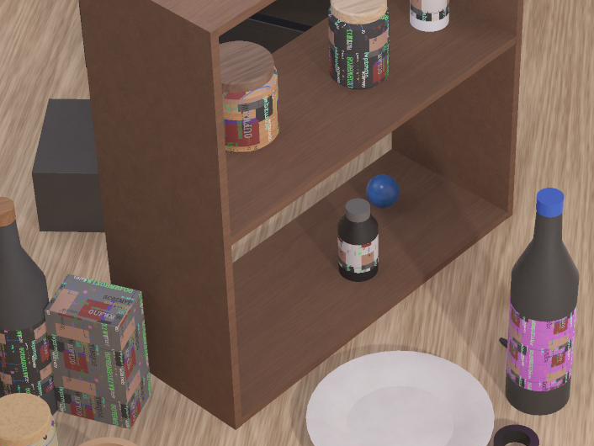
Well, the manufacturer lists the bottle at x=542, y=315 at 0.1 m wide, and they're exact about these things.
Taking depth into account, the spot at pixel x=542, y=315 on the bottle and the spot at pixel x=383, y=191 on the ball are 0.54 m apart.
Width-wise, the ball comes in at 0.06 m.
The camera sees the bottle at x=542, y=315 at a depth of 3.25 m.
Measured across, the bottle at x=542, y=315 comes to 0.1 m.
